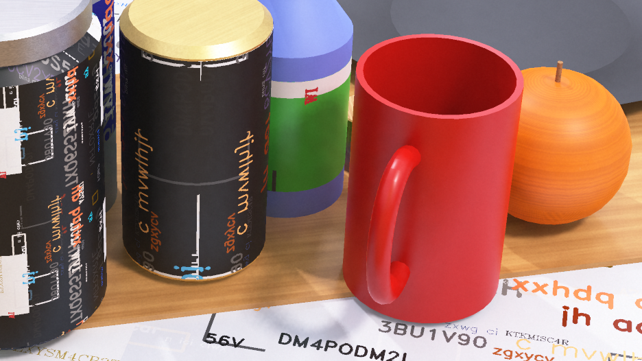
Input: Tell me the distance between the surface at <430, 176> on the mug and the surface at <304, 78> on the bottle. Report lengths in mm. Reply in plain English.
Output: Straight line: 91 millimetres.
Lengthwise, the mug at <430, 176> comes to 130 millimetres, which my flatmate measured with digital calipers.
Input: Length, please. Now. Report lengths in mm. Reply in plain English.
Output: Using the given value, 130 millimetres.
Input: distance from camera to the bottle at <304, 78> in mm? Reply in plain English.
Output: 756 millimetres from the camera.
